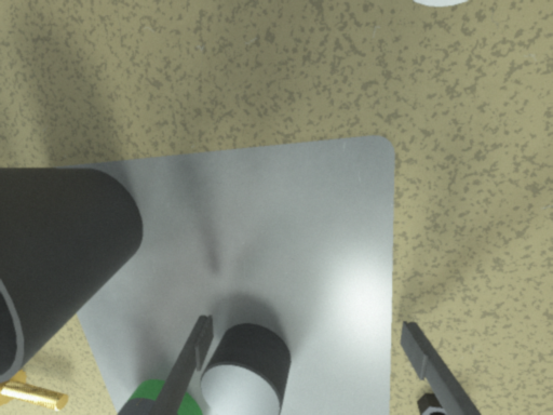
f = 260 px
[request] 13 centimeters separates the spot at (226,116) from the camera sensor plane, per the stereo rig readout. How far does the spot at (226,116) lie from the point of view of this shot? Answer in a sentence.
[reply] The distance between the lens and the spot at (226,116) is 13 centimeters.
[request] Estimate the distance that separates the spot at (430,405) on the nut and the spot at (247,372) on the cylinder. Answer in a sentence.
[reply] A string stretched from the spot at (430,405) on the nut to the spot at (247,372) on the cylinder would measure 10.5 centimeters.
